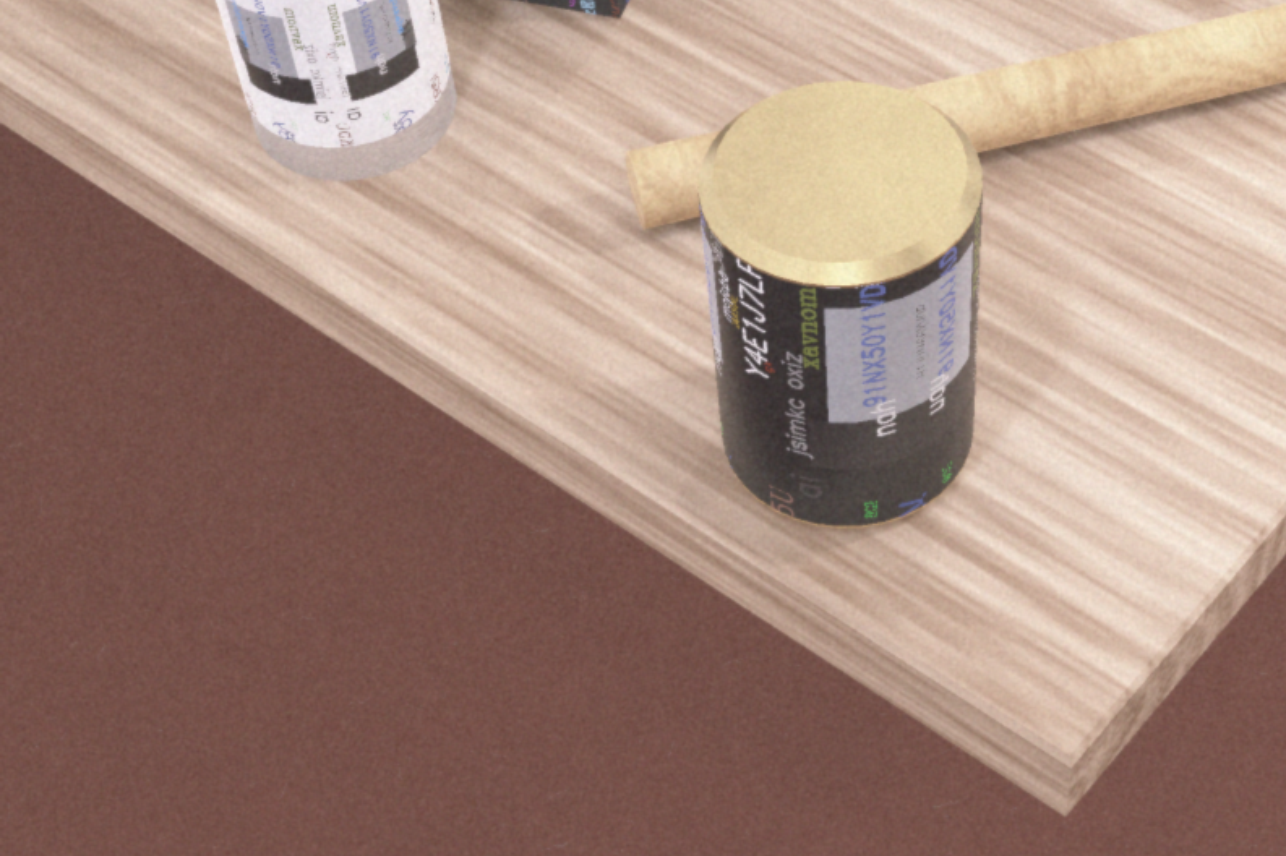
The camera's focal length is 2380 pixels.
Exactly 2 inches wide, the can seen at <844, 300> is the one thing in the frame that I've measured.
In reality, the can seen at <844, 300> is 2 inches wide.
